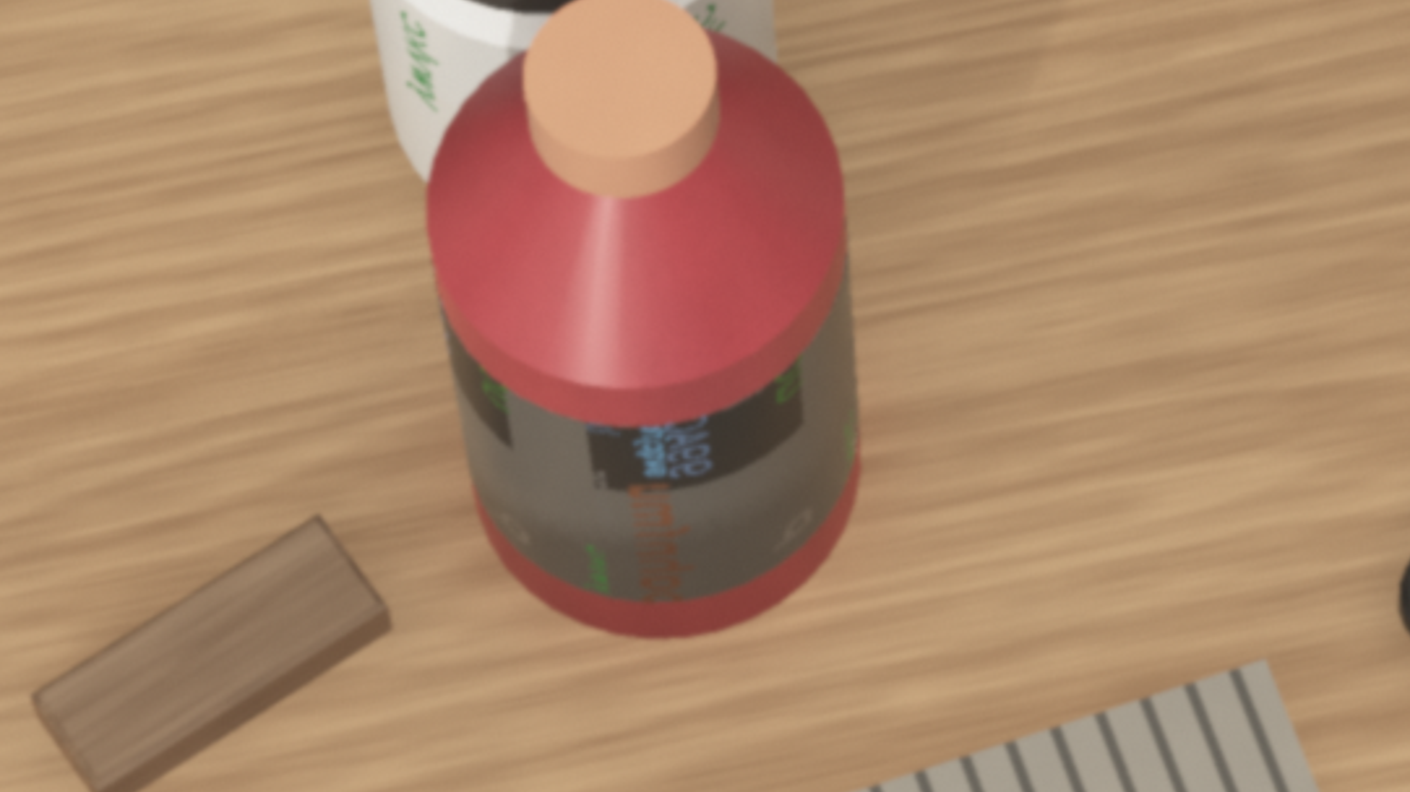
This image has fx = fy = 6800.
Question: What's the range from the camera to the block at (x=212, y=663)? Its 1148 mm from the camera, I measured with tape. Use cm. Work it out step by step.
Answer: Distance ≈ 114.8 cm, as given
So the depth is 114.8 cm.
